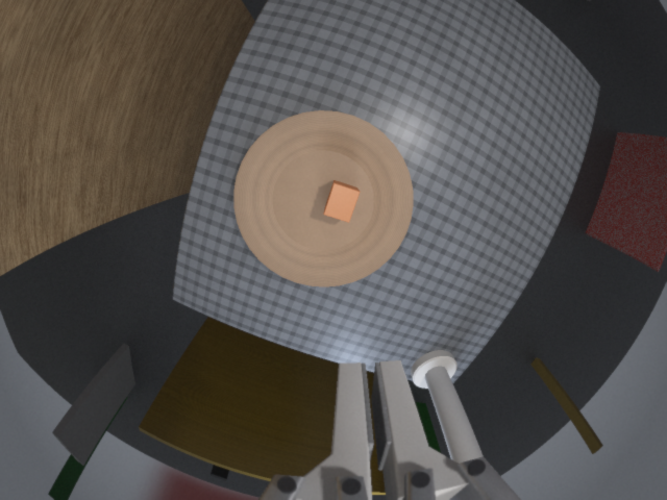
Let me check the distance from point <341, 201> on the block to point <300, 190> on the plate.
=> Estimated: 66 mm.
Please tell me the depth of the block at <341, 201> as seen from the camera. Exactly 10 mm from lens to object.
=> Roughly 294 mm. The 10 mm figure must have the wrong number or unit.
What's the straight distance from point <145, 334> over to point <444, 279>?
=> Estimated: 1893 mm.
